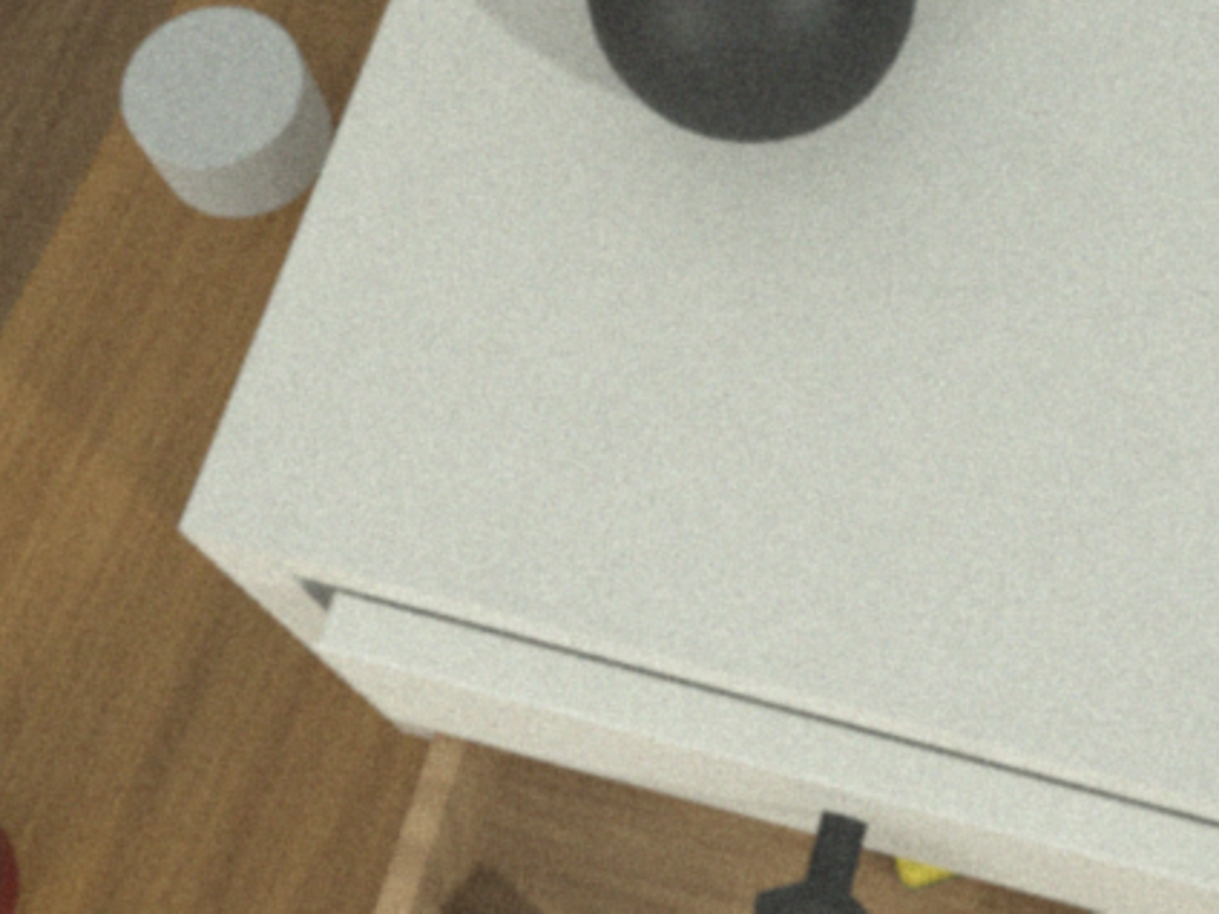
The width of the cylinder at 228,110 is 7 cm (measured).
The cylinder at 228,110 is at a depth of 85 cm.
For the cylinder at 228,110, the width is 7 cm.
